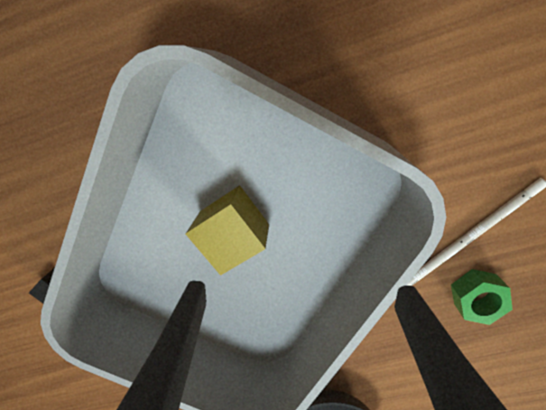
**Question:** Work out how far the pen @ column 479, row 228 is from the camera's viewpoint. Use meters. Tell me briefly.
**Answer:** The pen @ column 479, row 228 sits about 0.278 m away.

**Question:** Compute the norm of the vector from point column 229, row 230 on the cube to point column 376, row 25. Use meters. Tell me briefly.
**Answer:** About 0.173 m apart.

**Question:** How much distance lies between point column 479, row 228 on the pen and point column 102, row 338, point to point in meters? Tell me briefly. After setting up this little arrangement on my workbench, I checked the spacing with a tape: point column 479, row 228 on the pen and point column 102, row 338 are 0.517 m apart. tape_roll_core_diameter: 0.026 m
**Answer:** I'll go with the given 0.517 m.

